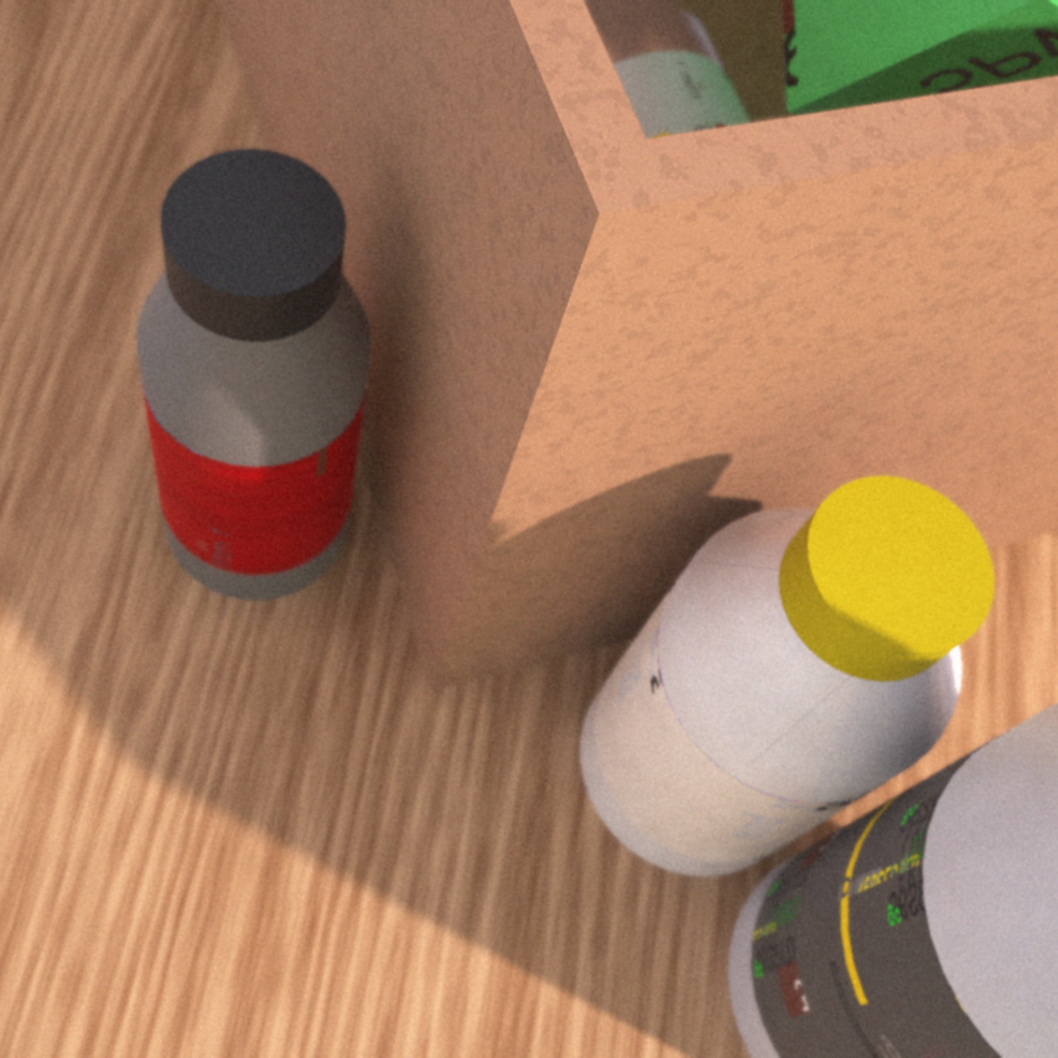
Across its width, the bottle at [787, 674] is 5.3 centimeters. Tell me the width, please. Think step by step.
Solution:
True size: about 5.3 cm (from the question)
There's nothing to calculate: the width is 5.3 cm.
